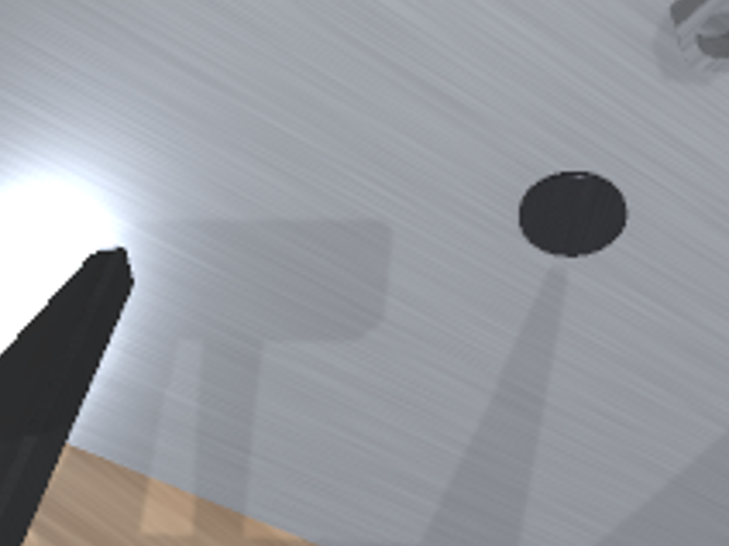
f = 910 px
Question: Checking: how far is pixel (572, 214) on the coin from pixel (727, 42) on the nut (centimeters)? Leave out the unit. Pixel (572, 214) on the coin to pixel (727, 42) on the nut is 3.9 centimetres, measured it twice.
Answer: 3.9

